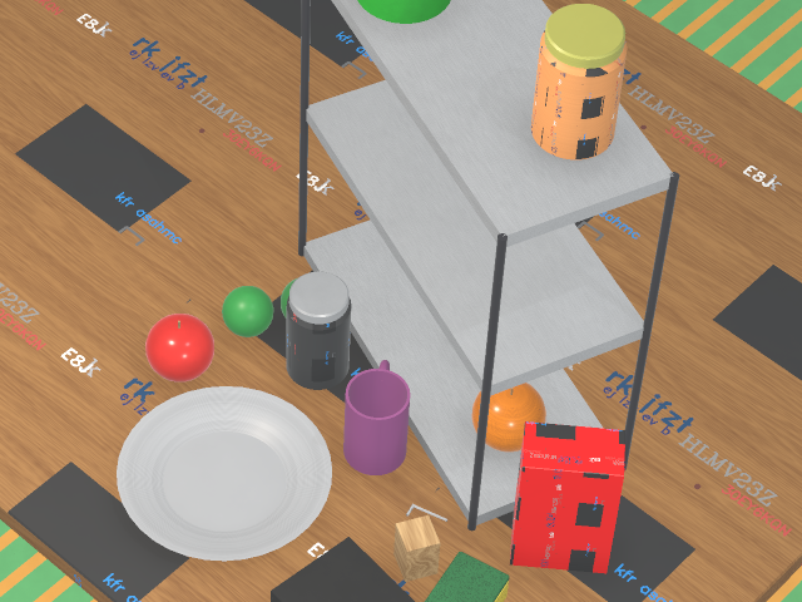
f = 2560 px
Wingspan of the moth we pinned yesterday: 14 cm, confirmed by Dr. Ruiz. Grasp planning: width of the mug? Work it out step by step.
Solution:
Distance ≈ 265.8 cm
Edge pixels: (344, 416), (407, 418)
Apparent size = sqrt((407 - 344)^2 + (418 - 416)^2) = 63 px
True size = distance * apparent size / focal length = 265.8 * 63 / 2560 = 6.5 cm
